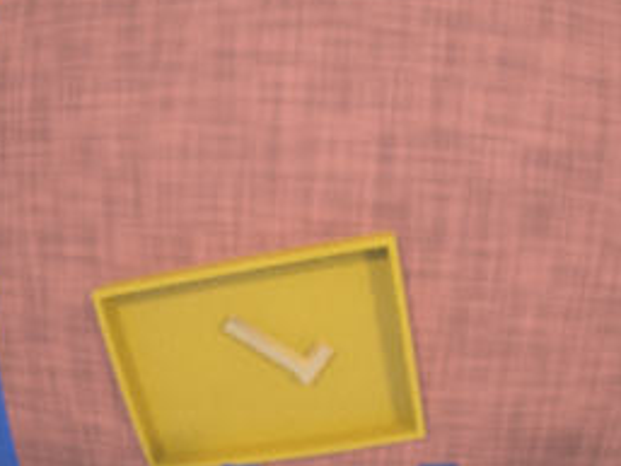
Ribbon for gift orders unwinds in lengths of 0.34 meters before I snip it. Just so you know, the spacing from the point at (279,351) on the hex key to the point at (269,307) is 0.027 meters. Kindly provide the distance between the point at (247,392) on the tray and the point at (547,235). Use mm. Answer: 214 millimeters
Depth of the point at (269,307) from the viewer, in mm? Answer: 326 millimeters
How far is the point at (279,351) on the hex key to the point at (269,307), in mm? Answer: 27 millimeters
